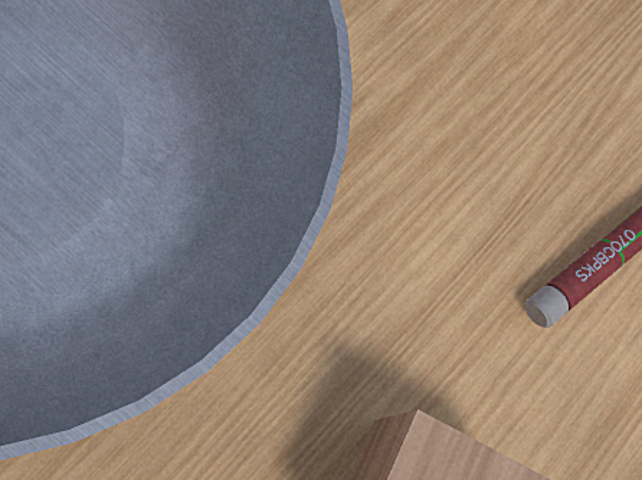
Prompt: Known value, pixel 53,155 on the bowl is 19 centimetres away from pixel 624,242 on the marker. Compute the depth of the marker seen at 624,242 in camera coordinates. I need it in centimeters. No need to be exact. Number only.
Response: 31

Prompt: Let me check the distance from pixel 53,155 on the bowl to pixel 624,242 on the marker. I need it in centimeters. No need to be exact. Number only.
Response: 19

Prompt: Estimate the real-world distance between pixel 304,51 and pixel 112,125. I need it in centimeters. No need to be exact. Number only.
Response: 7

